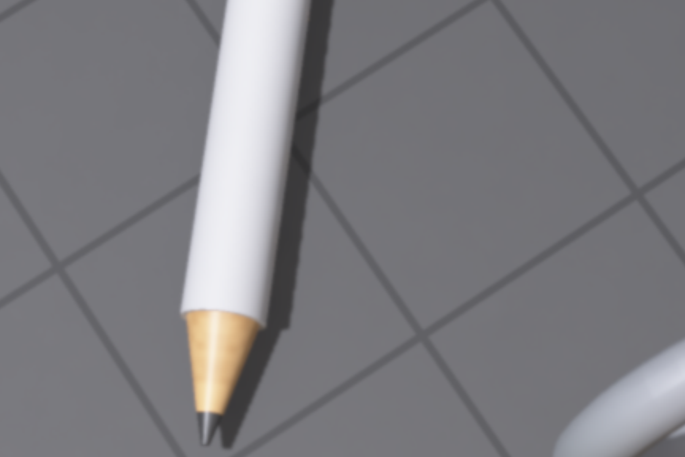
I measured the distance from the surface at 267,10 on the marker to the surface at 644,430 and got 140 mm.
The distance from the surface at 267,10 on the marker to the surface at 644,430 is 140 mm.
